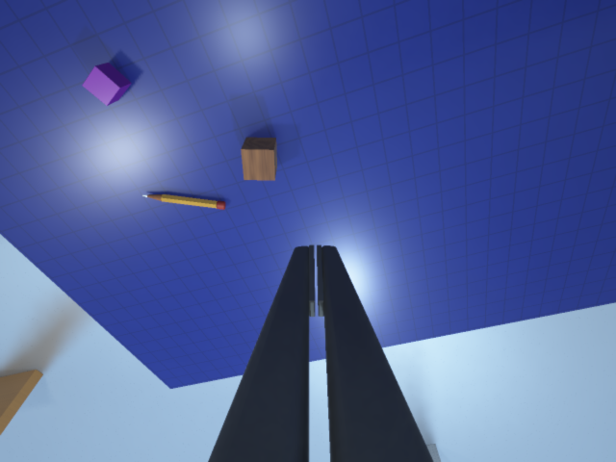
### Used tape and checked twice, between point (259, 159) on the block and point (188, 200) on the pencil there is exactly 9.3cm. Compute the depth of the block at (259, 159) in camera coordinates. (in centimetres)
25.1cm.

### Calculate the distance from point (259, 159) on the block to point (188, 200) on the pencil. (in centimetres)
9.3cm.

